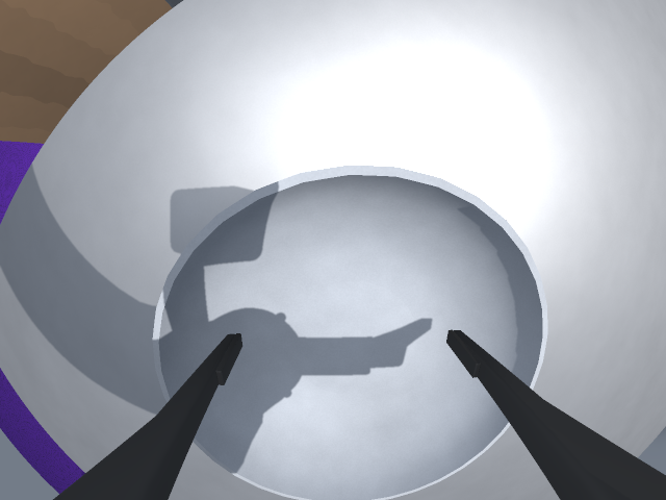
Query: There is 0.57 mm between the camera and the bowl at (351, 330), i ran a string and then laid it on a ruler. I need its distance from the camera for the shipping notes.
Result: I think there's been a mix-up: it looks like 145 mm, not 0.57 mm.
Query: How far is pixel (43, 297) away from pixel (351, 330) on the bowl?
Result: 228 mm or so.
